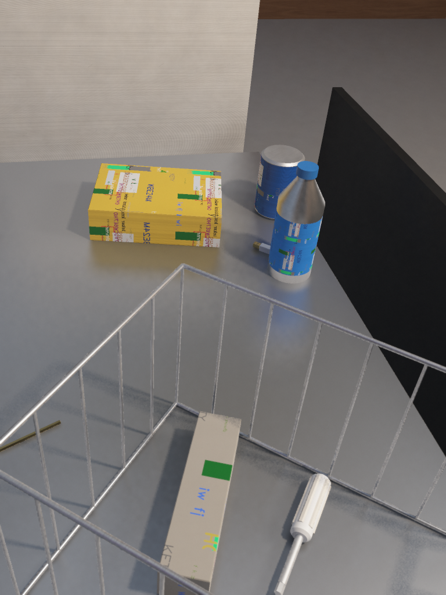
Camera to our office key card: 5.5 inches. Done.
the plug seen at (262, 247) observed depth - 39.3 inches
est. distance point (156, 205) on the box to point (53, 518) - 21.5 inches
